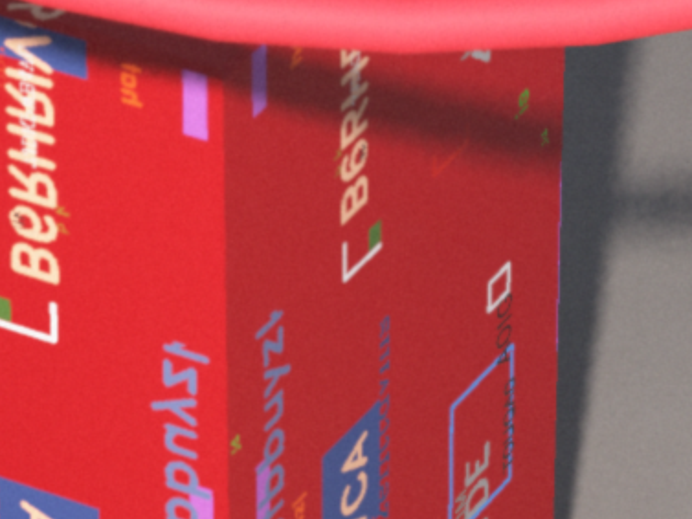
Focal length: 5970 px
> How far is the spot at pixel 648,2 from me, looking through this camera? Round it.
approximately 52cm
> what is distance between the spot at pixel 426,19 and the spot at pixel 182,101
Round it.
approximately 8cm
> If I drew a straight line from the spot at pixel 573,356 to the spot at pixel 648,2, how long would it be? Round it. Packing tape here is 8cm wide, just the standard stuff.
approximately 26cm
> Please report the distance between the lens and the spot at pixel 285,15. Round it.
approximately 53cm
